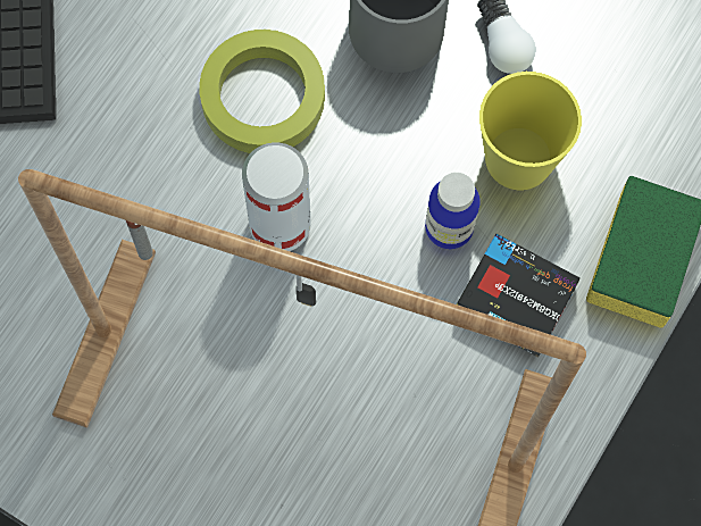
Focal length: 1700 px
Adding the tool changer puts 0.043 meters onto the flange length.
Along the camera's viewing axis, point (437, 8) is 1.42 meters out.
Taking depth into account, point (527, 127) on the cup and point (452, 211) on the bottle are 0.15 meters apart.
